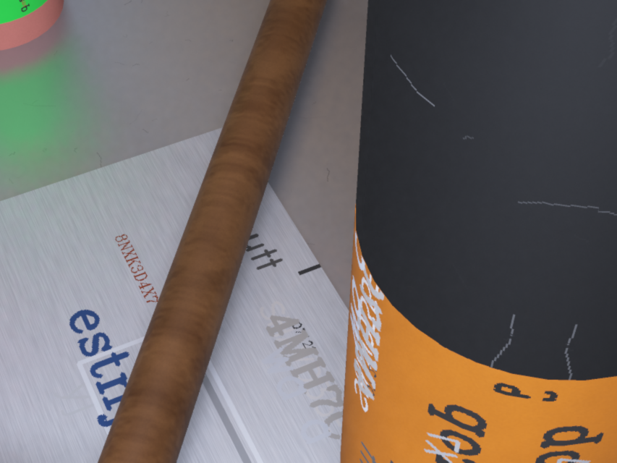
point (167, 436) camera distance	396 mm
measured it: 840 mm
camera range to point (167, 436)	840 mm
